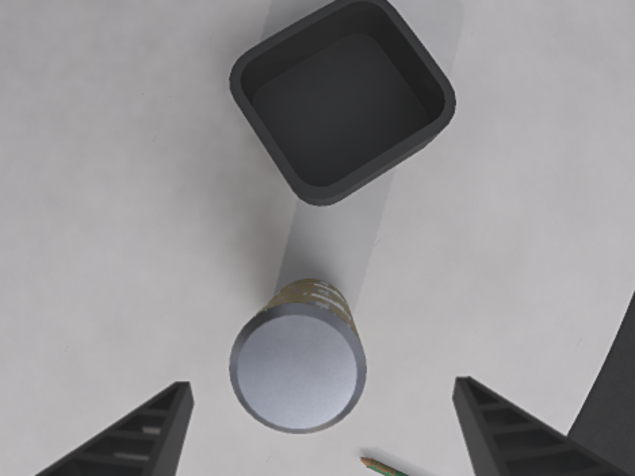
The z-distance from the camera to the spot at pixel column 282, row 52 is 27cm.
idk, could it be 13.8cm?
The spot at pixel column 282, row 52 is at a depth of 27cm.
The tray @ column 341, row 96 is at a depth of 30.2cm.
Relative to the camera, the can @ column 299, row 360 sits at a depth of 16.9cm.
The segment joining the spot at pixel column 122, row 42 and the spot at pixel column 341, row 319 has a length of 27.2cm.
